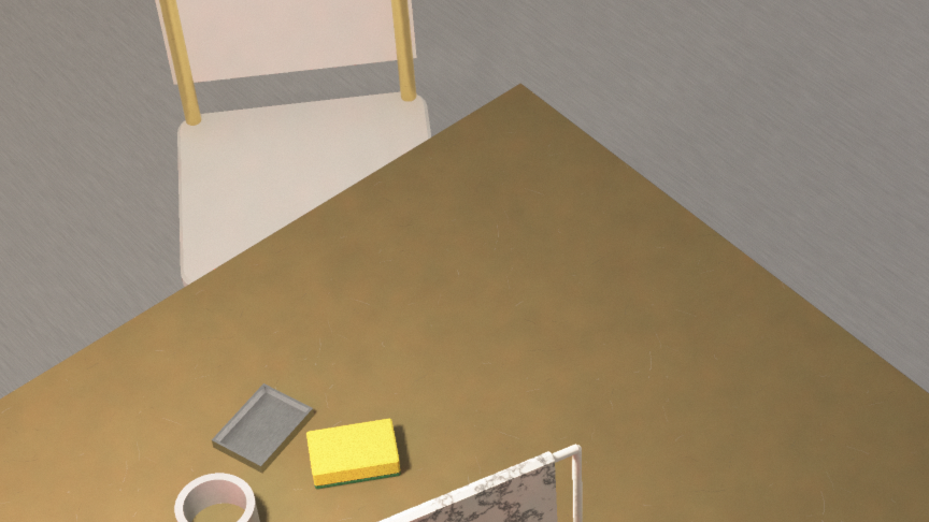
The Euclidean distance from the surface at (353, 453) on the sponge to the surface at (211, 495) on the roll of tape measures 0.18 meters.
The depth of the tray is 2.44 meters.
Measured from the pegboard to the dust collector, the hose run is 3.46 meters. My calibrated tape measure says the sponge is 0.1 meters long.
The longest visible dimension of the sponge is 0.1 meters.
